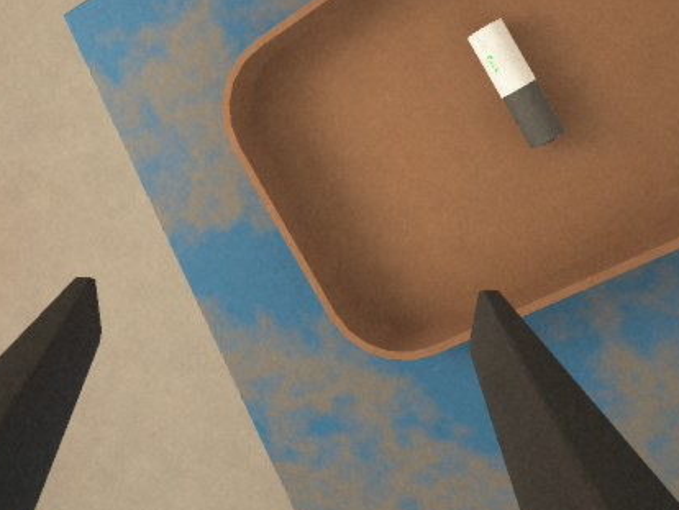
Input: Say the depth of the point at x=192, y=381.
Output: The range from the camera to the point at x=192, y=381 is 124.4 cm.
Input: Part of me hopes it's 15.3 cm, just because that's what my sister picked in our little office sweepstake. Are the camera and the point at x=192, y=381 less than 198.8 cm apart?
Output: Yes.
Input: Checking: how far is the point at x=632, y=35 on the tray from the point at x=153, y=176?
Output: The Euclidean distance from the point at x=632, y=35 on the tray to the point at x=153, y=176 measures 28 cm.
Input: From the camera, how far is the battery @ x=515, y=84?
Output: The camera sees the battery @ x=515, y=84 at a depth of 32.3 cm.
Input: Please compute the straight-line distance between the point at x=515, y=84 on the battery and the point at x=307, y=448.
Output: In the real scene, the point at x=515, y=84 on the battery and the point at x=307, y=448 are separated by 25.5 cm, point to point.
